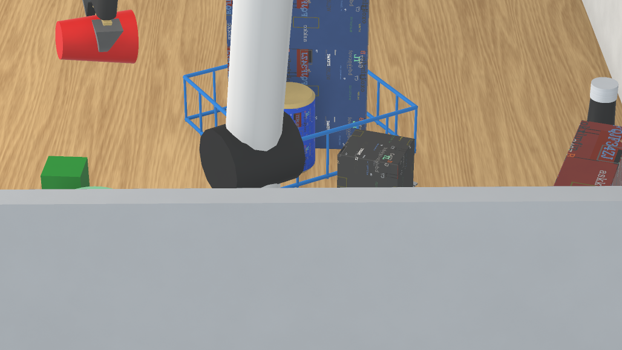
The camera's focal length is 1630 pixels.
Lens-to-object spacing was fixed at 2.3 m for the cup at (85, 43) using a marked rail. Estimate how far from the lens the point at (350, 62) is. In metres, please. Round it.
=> It's 2.2 m away.
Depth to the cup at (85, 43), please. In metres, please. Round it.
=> It's 2.3 m, as stated.
